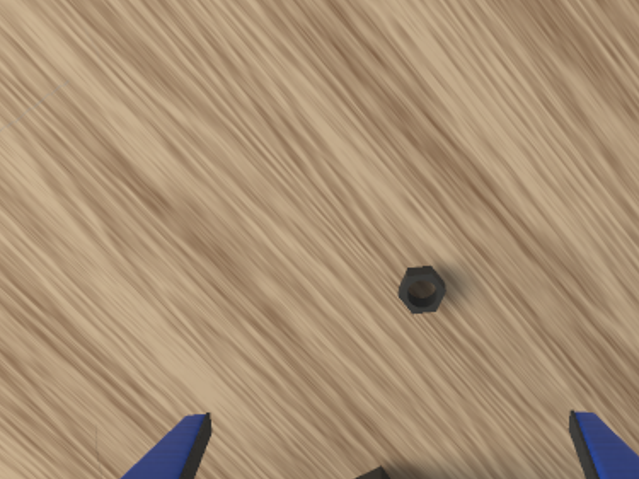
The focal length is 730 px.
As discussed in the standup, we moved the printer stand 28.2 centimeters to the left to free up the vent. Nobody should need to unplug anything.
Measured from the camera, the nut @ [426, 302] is 17 centimeters away.
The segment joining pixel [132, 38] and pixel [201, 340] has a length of 7.3 centimeters.
